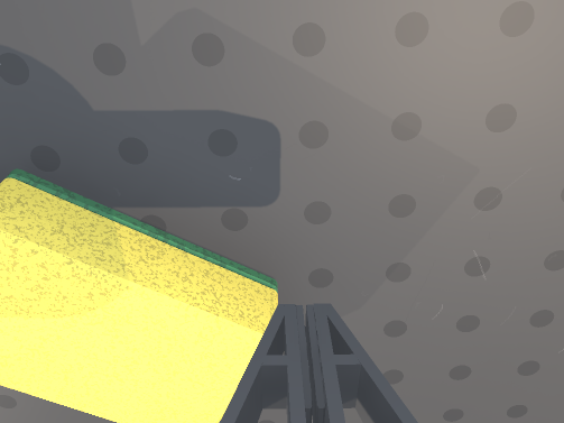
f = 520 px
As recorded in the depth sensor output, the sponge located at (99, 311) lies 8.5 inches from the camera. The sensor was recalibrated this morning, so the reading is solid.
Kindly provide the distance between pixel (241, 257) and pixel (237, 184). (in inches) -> 1.6 inches
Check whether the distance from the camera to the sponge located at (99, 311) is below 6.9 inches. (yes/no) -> no
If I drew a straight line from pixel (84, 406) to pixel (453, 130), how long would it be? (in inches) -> 8.5 inches
